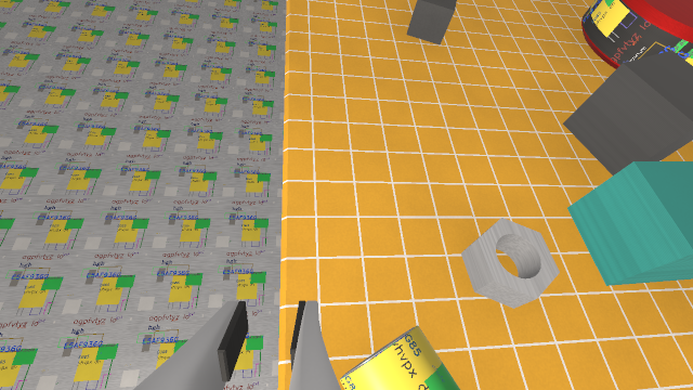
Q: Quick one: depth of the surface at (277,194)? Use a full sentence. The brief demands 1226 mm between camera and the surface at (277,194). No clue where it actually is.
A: The camera sees the surface at (277,194) at a depth of 1040 mm.
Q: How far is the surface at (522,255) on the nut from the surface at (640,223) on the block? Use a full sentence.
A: As the crow flies, the surface at (522,255) on the nut to the surface at (640,223) on the block is 40 mm.
